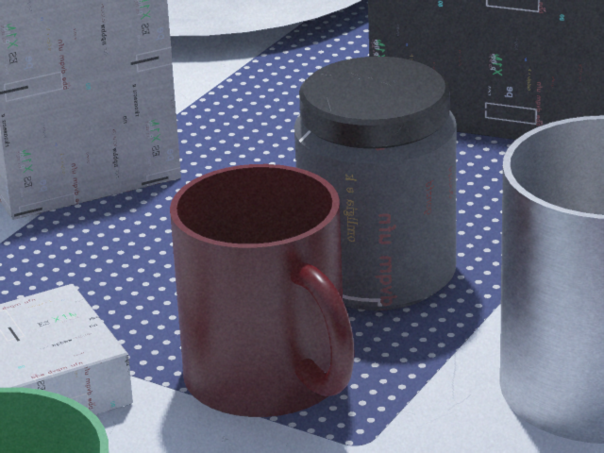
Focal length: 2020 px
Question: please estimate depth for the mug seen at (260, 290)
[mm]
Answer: Roughly 859 millimetres

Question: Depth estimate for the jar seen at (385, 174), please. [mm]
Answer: Roughly 921 millimetres

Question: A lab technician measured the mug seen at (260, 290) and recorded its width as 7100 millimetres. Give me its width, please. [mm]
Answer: 7100 millimetres can't be right. It looks like about 73 millimetres.

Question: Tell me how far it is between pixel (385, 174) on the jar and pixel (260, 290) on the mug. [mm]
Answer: Roughly 97 millimetres

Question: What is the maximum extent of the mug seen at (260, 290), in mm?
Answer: Roughly 114 millimetres

